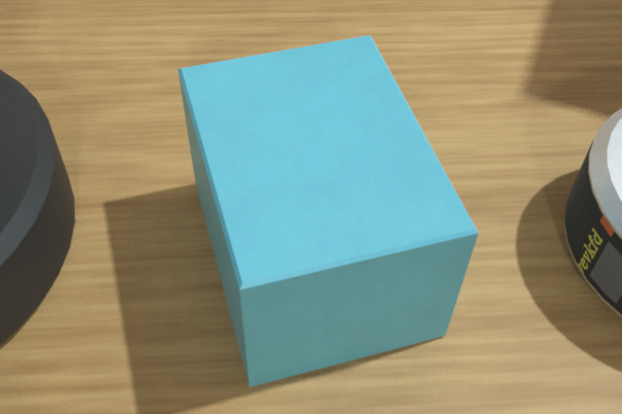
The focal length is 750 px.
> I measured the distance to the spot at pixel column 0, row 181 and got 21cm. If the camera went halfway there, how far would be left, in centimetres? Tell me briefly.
That would be 10.5cm.
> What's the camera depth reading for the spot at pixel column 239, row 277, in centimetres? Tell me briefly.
The depth is 17.1cm.
